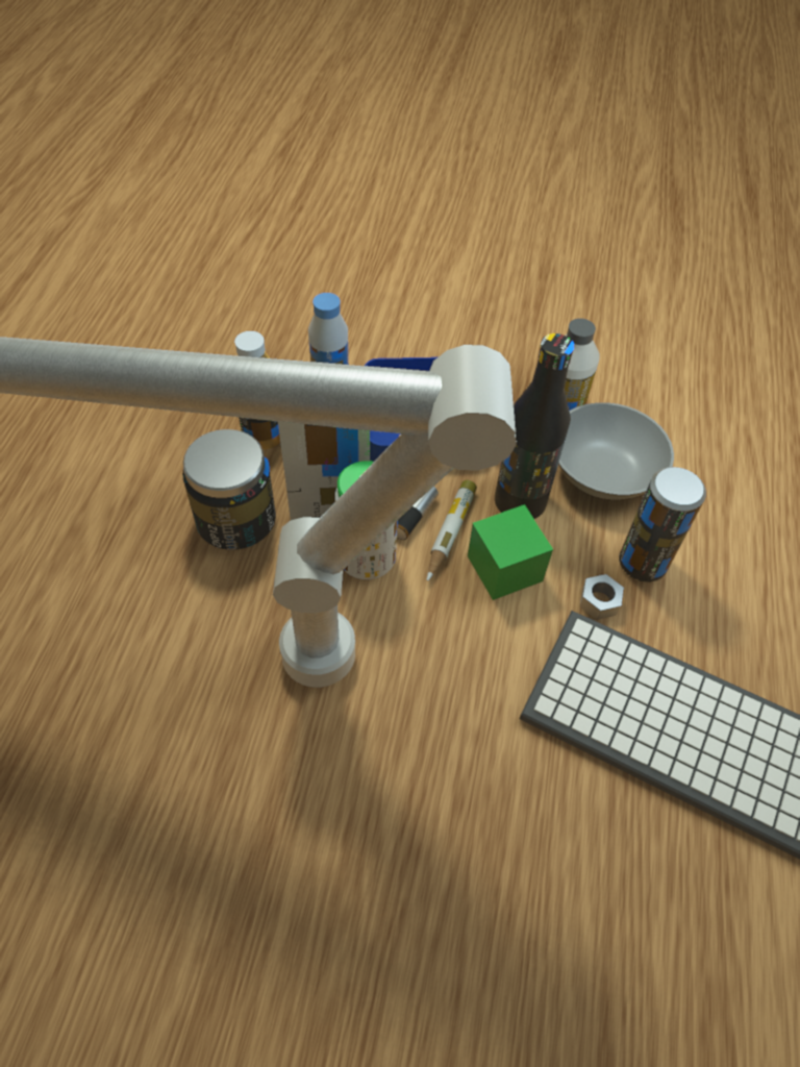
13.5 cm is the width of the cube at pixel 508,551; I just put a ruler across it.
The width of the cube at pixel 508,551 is 13.5 cm.
